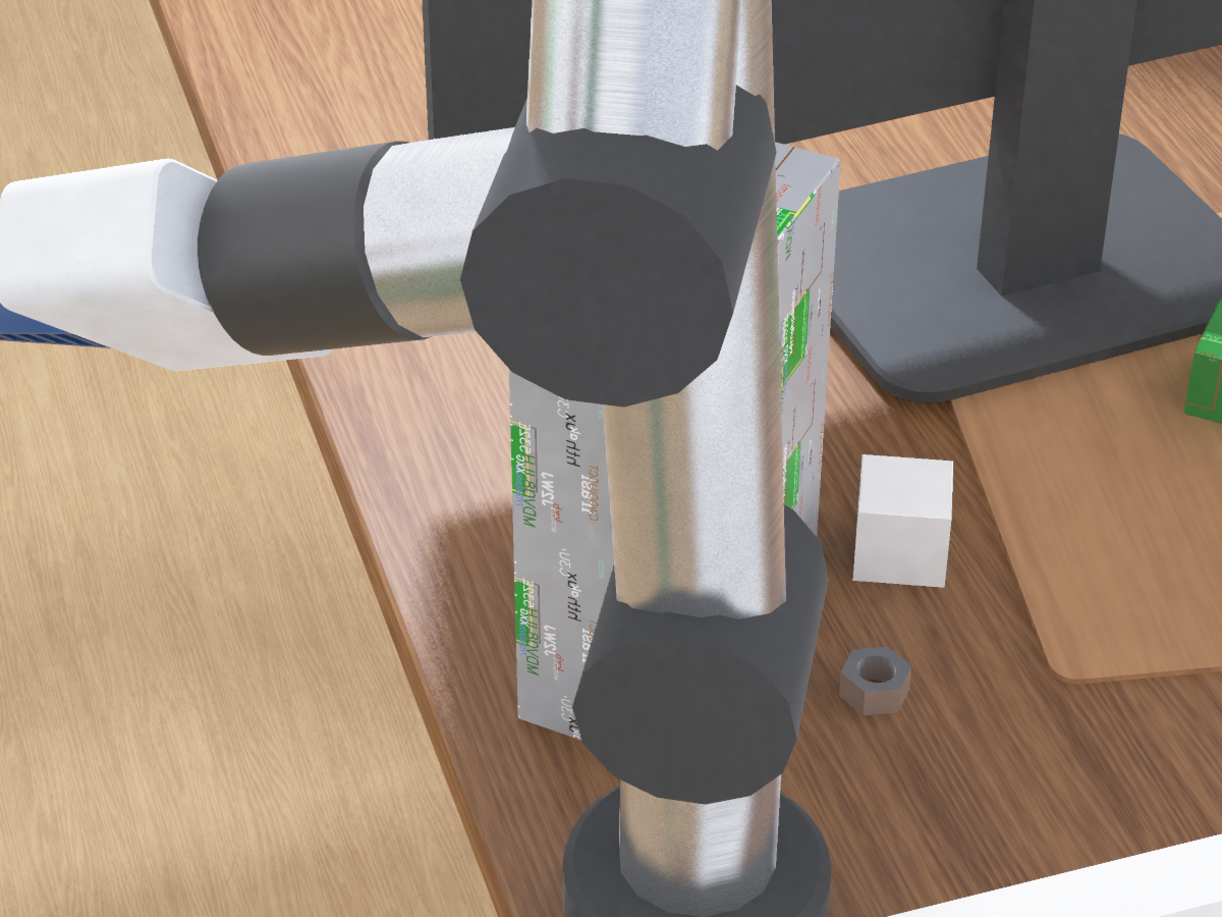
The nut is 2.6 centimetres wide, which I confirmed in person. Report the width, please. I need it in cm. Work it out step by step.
Real span = 2.6 cm, as given
There's nothing to calculate: the width is 2.6 cm.
